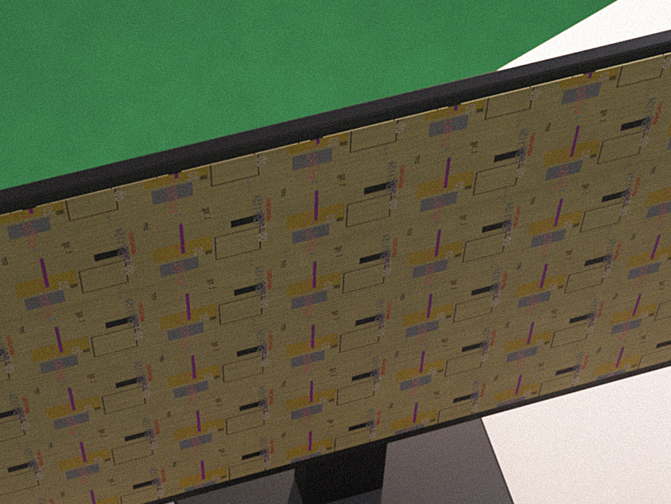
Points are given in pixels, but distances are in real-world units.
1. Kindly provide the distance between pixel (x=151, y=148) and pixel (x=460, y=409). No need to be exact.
130 cm.
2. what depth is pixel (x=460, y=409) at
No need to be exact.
120 cm.
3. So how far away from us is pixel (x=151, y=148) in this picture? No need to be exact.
245 cm.
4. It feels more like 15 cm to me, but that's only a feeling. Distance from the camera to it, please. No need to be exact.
245 cm.
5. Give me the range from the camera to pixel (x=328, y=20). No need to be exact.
256 cm.
